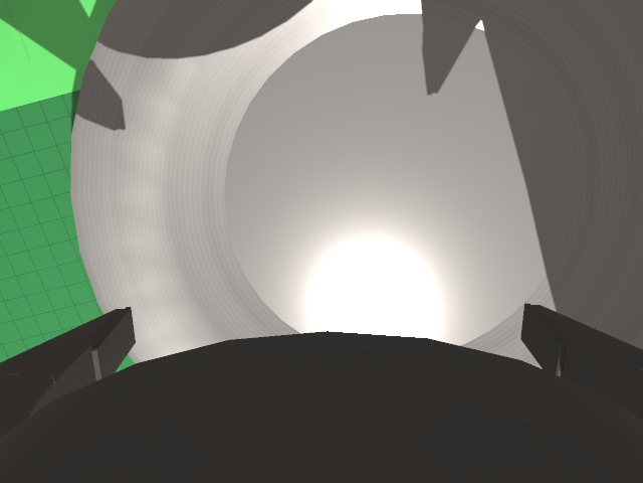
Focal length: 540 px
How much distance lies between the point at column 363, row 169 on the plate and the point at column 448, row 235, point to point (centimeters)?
4.4 cm
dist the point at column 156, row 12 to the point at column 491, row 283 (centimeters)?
16.3 cm
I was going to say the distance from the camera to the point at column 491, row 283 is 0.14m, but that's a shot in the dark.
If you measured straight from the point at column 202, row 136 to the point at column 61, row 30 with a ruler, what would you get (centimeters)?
6.3 cm
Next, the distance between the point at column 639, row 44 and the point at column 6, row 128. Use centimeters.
23.4 cm
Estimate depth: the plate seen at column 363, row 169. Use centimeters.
20.9 cm
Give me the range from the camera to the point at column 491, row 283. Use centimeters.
22.3 cm
